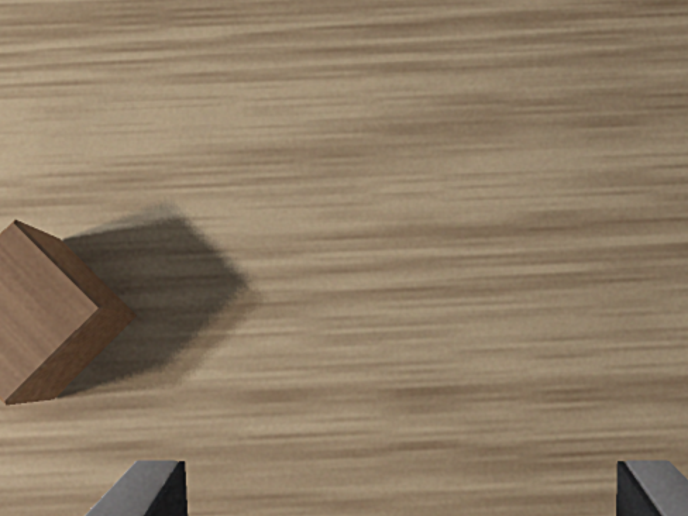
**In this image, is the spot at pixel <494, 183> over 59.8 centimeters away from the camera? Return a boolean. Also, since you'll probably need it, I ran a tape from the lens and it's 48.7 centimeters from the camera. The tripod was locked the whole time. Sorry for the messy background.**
false

